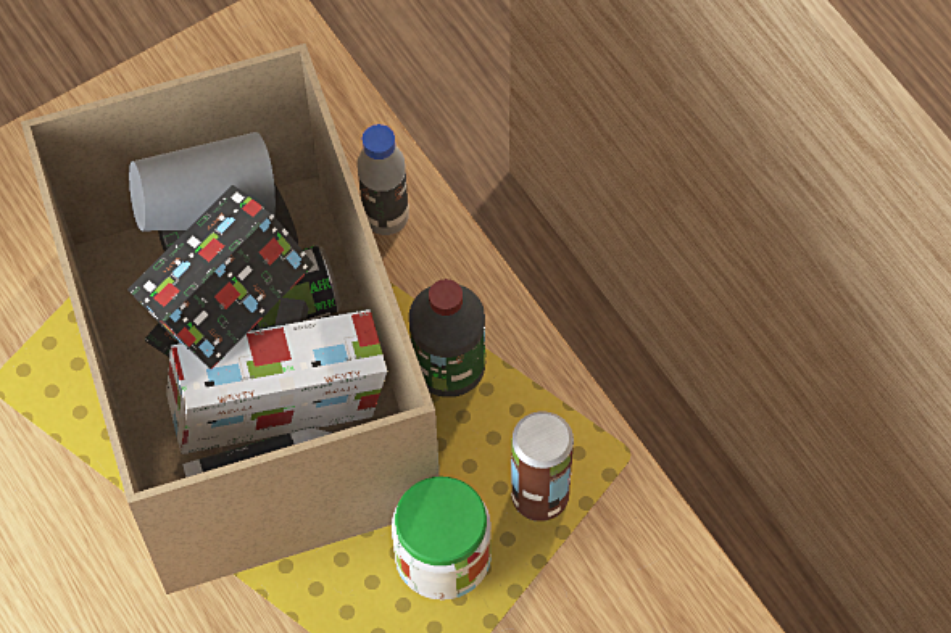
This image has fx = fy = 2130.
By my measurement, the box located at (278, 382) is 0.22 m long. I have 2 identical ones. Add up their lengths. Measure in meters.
0.44 m
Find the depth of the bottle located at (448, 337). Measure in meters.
2.18 m
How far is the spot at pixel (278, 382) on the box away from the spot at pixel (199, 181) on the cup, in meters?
0.21 m
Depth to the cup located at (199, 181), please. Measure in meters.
2.09 m
